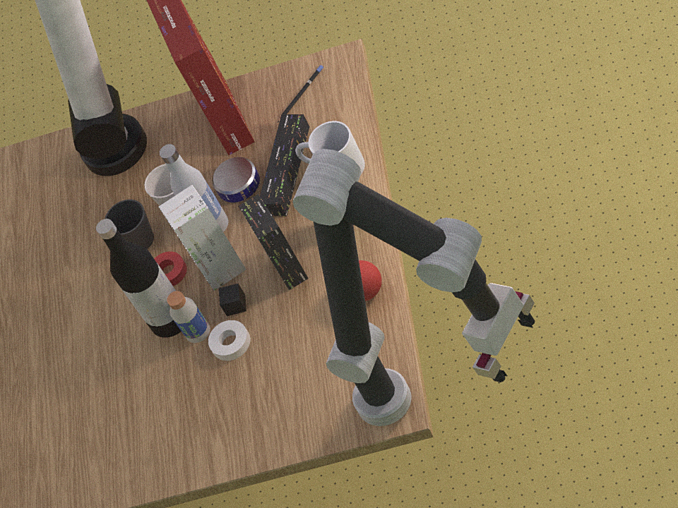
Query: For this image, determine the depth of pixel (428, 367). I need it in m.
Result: 3.99
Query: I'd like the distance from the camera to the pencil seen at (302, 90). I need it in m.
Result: 3.61
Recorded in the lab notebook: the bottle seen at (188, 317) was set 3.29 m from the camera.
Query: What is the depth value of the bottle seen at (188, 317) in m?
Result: 3.29
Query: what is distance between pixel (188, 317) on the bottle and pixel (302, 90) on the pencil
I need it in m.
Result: 0.56
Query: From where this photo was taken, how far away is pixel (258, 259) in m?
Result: 3.41
